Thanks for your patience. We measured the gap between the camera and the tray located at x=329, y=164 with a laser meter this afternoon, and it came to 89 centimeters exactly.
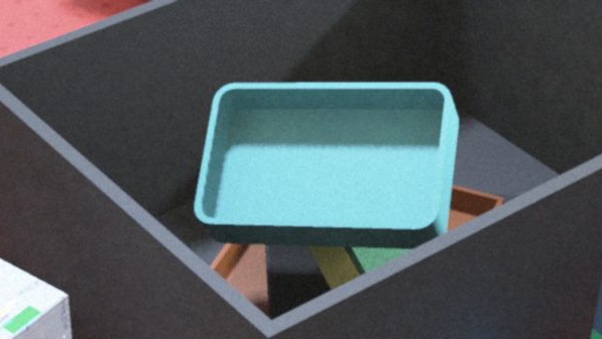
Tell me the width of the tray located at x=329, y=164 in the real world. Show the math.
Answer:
Distance from the camera = 89.0 cm, as given
Endpoints: (324, 246), (329, 83)
Apparent span = √((329 − 324)² + (246 − 83)²) = 163 px
Focal length ≈ 1610 px
Actual span = distance from the camera × apparent span / focal length = 89.0 × 163 / 1610 = 9.0 cm
